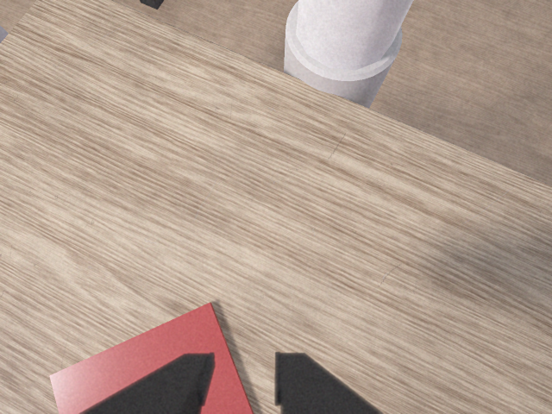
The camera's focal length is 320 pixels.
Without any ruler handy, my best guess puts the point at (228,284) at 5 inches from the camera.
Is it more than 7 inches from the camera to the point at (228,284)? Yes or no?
Yes
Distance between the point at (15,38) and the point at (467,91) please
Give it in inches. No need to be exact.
Approx. 56 inches
